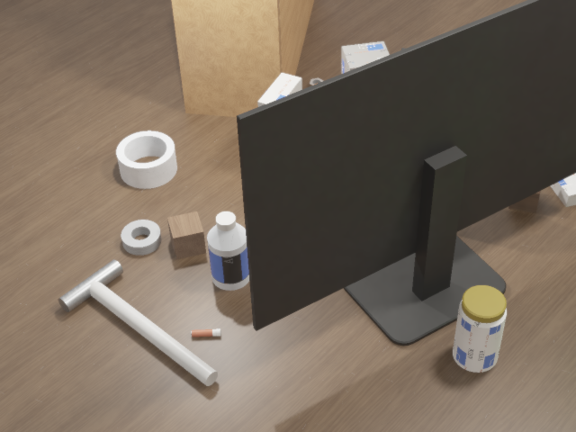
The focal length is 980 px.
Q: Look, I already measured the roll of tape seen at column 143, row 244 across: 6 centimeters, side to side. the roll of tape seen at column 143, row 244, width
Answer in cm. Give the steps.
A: Physical size = 6.0 cm (given)
Answer: 6.0 cm
